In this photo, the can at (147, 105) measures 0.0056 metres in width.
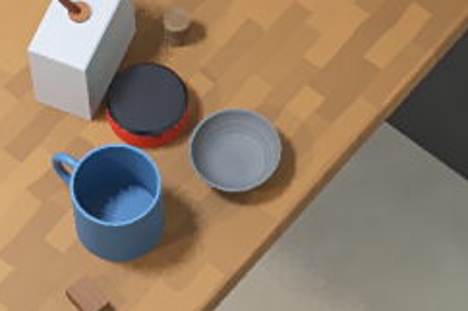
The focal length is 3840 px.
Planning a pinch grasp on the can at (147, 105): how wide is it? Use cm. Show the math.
0.0056 metres can't be right, so I'll go by the picture.
Distance: about 394.0 cm
Edge pixels: (107, 106), (188, 106)
Size in the image = 188 - 107 = 81 px
Physical size = distance * size in the image / focal length = 394.0 * 81 / 3840 = 8.3 cm
